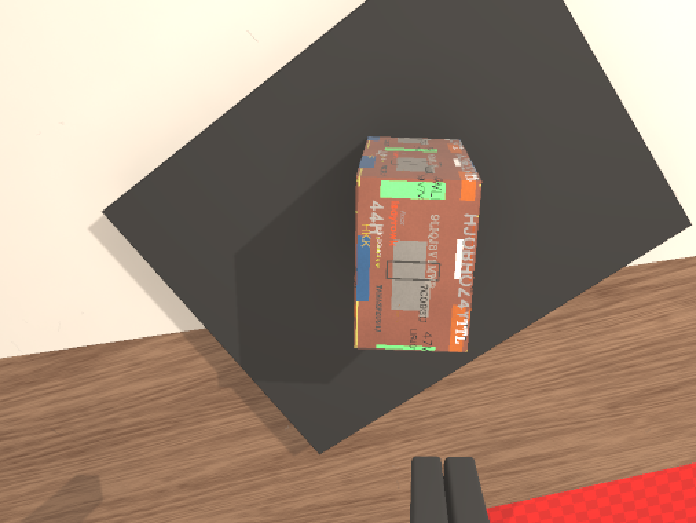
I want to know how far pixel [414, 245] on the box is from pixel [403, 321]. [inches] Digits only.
1.1
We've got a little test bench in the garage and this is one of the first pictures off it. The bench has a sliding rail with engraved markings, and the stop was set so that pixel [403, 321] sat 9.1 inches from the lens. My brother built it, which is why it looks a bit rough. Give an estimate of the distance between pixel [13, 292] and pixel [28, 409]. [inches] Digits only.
2.9
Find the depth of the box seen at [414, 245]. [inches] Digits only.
8.7
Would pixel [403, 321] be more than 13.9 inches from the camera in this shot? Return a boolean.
False
